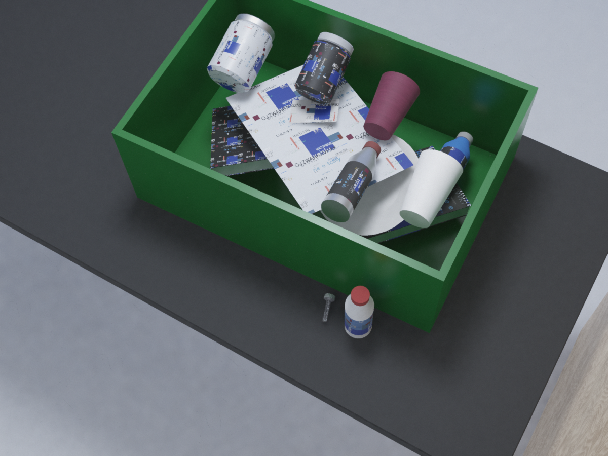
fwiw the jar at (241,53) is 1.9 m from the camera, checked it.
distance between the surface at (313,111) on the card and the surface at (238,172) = 0.21 m
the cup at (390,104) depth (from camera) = 1.85 m
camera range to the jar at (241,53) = 1.9 m
